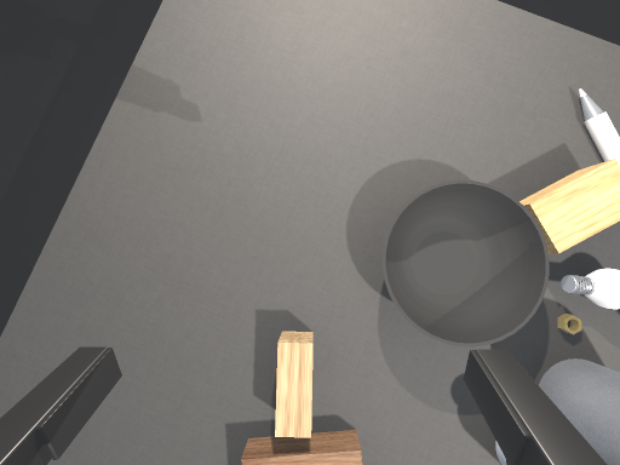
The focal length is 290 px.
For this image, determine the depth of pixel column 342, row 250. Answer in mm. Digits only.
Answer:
296
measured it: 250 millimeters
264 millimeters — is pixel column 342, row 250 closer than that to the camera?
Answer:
Yes
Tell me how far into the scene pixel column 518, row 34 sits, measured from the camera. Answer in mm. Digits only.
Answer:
263
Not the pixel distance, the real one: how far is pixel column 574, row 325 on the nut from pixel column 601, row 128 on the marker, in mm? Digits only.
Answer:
164
